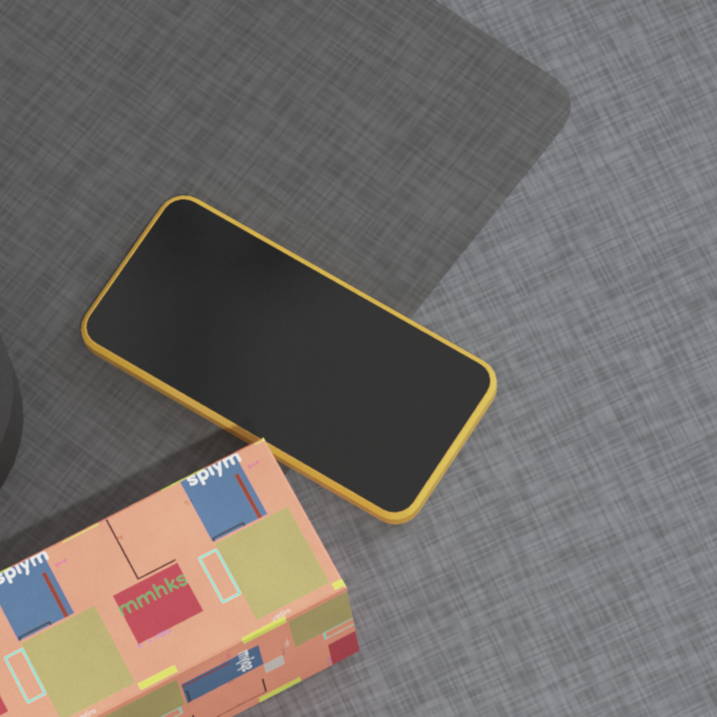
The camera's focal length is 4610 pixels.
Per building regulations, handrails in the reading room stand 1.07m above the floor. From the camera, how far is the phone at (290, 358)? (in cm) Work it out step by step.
Actual size ≈ 14.3 cm
Edges: (122, 261), (456, 455)
Size in pixels = √((456 − 122)² + (455 − 261)²) = 386 px
Distance = focal length × actual size / size in pixels = 4610 × 14.3 / 386 = 170.8 cm
